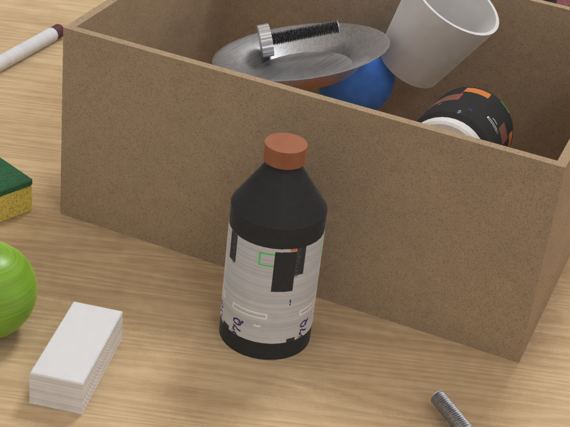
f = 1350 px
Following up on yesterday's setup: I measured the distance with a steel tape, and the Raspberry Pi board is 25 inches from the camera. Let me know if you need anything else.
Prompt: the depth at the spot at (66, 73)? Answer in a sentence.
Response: The scene depth at the spot at (66, 73) is 42.1 inches.

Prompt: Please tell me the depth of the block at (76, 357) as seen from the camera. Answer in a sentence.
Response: The block at (76, 357) is at a depth of 36.6 inches.

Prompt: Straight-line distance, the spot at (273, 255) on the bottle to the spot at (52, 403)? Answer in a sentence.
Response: The Euclidean distance from the spot at (273, 255) on the bottle to the spot at (52, 403) measures 7.2 inches.

